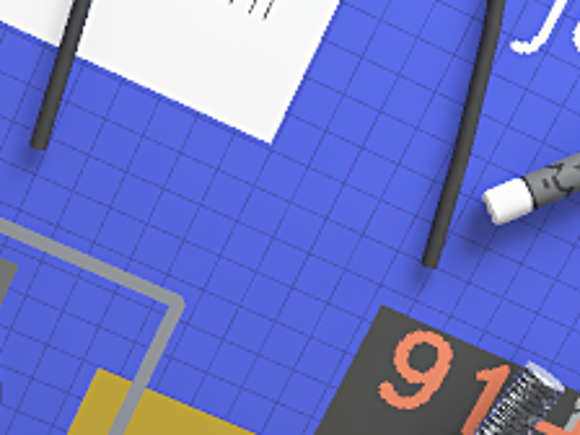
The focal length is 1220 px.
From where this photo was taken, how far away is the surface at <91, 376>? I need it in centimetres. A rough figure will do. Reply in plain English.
Estimated at 31 centimetres.
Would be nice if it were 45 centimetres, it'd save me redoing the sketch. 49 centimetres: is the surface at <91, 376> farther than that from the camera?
Nope
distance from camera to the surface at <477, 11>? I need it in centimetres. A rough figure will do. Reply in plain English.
Its depth is about 29 centimetres.
